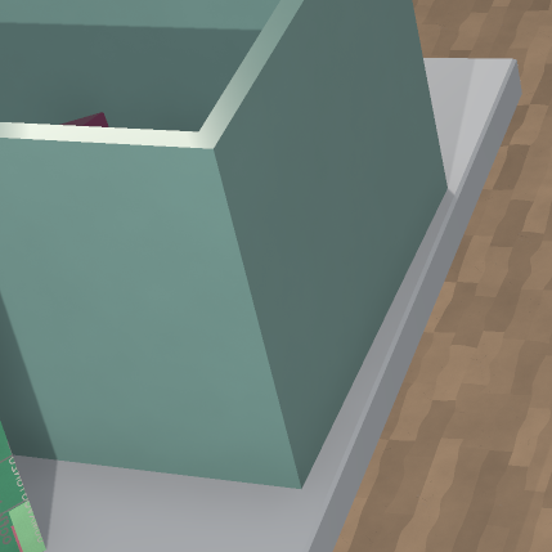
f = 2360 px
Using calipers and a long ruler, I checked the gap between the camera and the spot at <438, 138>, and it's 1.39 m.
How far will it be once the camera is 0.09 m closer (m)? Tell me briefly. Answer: Going by the figure you gave, it's 1.3 m.
